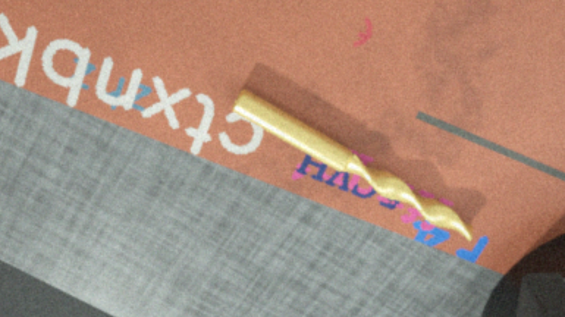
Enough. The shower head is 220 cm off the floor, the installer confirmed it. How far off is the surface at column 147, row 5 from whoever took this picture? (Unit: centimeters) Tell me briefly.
20.8 cm.
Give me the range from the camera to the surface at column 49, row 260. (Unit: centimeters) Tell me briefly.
About 25.6 cm from the camera.
